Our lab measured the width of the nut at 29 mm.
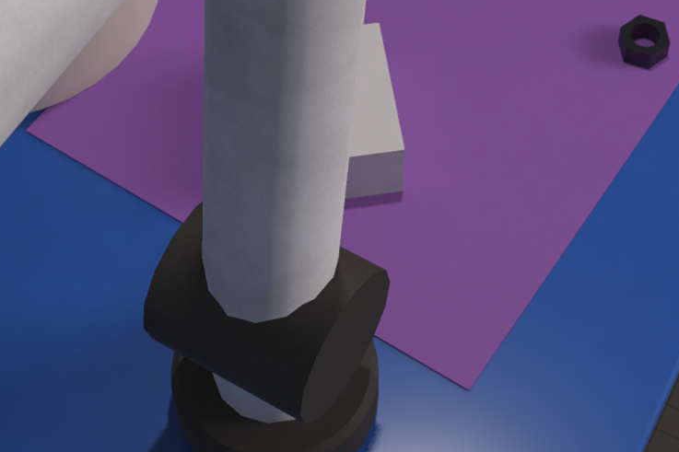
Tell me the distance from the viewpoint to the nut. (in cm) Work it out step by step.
True size = 2.9 cm (given)
Endpoints: (619, 34), (668, 49)
Size in pixels = √((668 − 619)² + (49 − 34)²) = 51 px
Focal length ≈ 1700 px
Distance = focal length × true size ÷ size in pixels = 1700 × 2.9 ÷ 51 = 96.7 cm
